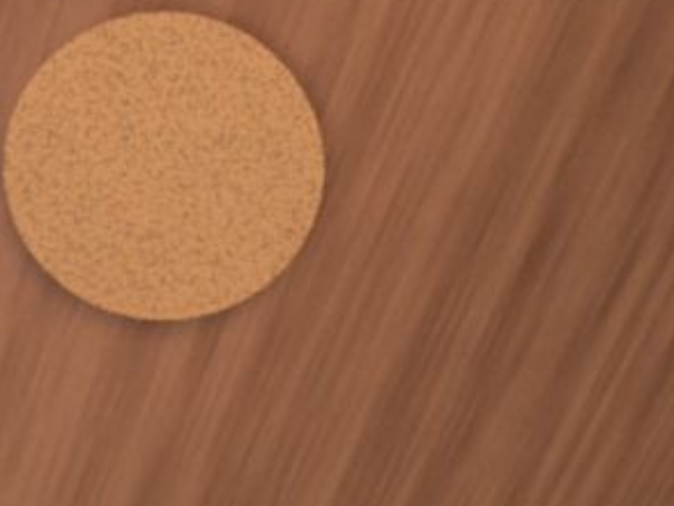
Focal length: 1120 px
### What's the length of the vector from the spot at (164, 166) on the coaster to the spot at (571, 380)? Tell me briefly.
Roughly 15.9 centimeters.

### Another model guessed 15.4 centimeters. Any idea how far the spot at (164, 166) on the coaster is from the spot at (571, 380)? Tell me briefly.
Looks like 15.9 centimeters.

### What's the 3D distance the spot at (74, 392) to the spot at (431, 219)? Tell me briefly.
About 13.4 centimeters apart.

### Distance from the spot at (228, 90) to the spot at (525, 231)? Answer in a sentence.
It comes to 10.9 centimeters.

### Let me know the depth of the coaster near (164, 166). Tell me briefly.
Looks like 35.1 centimeters.

